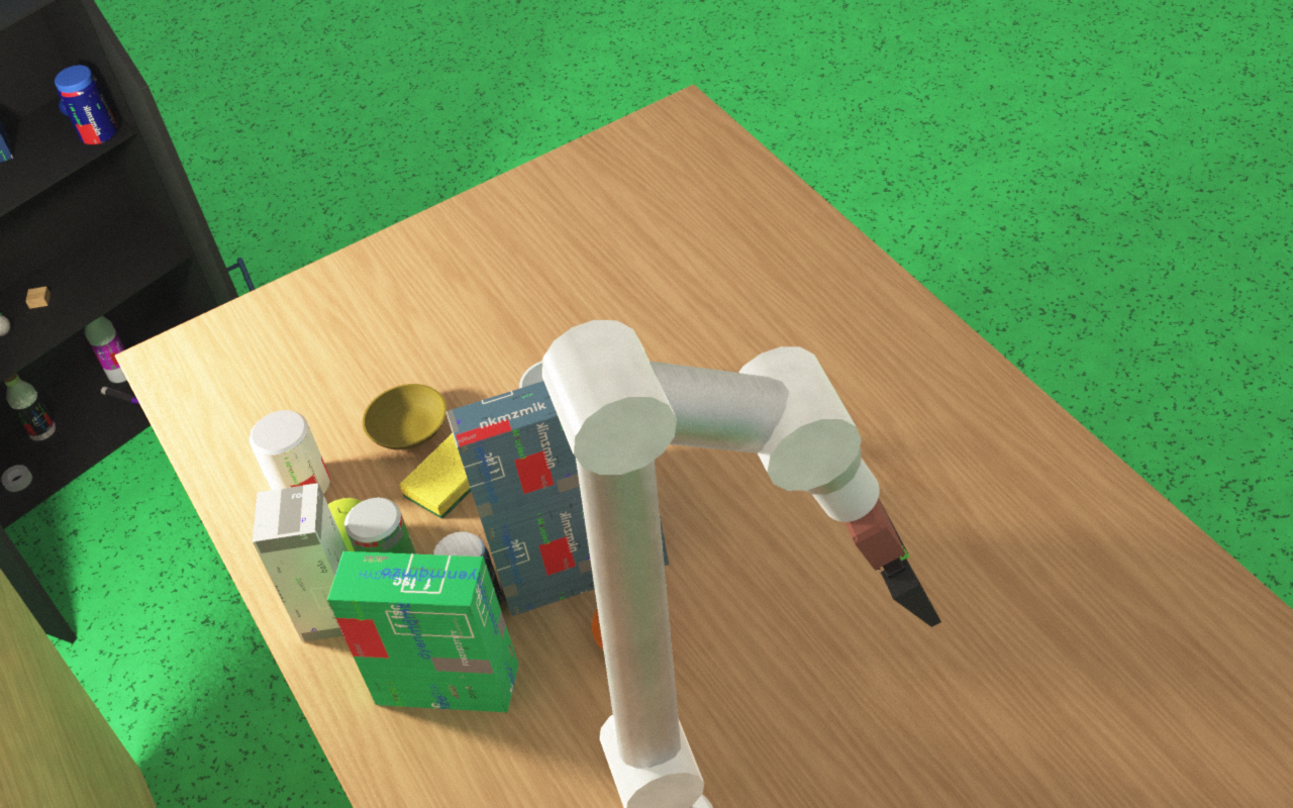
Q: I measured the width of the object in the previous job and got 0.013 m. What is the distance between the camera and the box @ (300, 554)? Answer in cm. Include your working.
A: Physical size ≈ 9.4 cm
Edges: (270, 577), (345, 545)
Size in pixels = √((345 - 270)² + (577 - 545)²) = 82 px
Focal length ≈ 1610 px
Distance = focal length · physical size / size in pixels = 1610 · 9.4 / 82 = 184.6 cm
